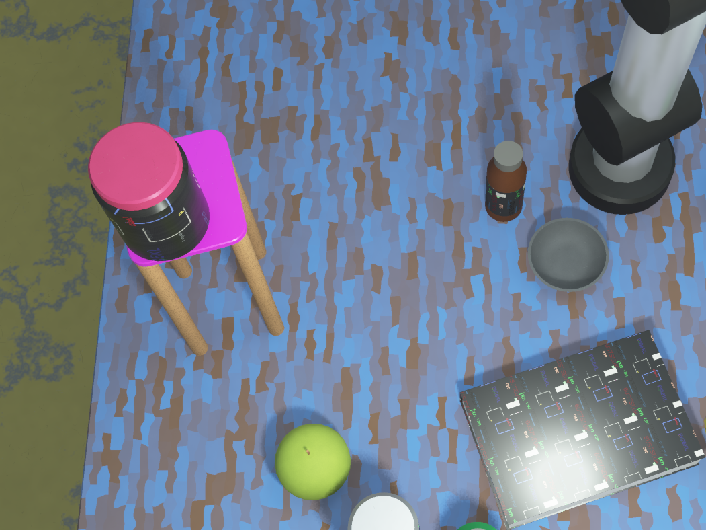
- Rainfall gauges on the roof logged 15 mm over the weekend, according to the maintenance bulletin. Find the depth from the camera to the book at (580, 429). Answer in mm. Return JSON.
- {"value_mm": 1174}
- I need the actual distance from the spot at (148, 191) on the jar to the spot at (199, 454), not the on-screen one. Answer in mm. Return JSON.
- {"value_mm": 399}
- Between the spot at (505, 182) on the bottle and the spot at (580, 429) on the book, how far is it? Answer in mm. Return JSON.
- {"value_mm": 268}
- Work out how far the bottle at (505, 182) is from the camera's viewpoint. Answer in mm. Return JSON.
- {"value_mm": 1222}
